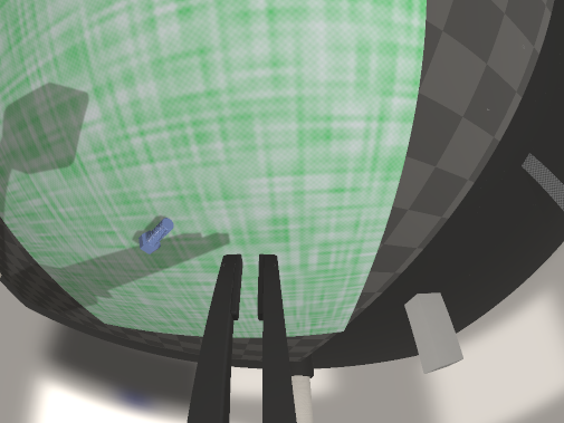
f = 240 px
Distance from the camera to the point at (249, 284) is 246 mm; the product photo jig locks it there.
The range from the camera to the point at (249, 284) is 246 mm.
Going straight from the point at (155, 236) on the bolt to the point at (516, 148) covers 2396 mm.
